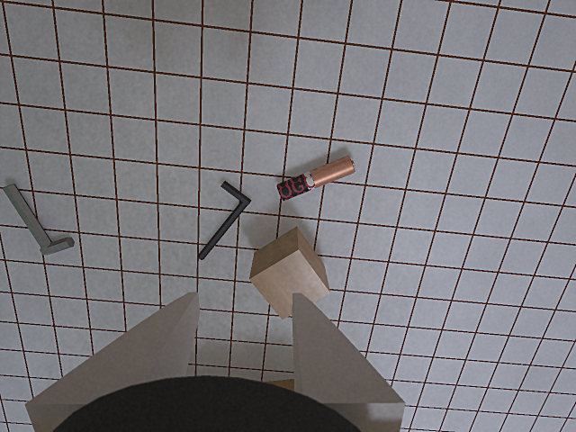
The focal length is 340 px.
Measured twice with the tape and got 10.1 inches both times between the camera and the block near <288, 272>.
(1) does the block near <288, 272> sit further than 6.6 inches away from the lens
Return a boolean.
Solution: true
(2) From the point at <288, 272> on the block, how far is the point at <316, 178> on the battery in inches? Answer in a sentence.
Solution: The Euclidean distance from the point at <288, 272> on the block to the point at <316, 178> on the battery measures 2.9 inches.
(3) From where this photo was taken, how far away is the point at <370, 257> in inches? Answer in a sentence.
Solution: The camera sees the point at <370, 257> at a depth of 11.9 inches.
